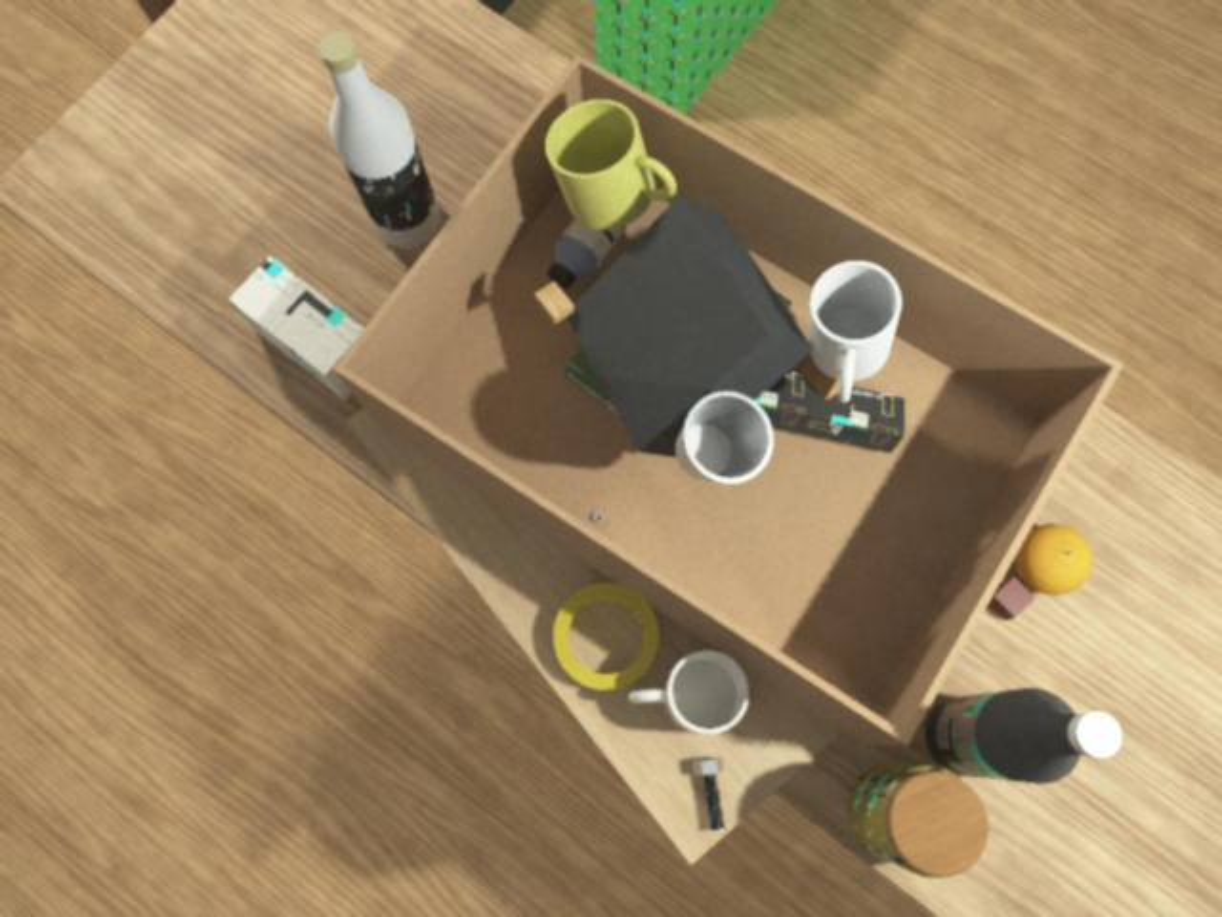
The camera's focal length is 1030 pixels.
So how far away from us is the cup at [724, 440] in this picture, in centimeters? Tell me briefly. About 96.5 centimetres from the camera.
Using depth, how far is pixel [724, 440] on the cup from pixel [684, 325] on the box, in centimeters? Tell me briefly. Approximately 11.4 centimetres.
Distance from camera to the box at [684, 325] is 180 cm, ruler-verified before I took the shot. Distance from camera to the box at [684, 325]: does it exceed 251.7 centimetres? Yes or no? no
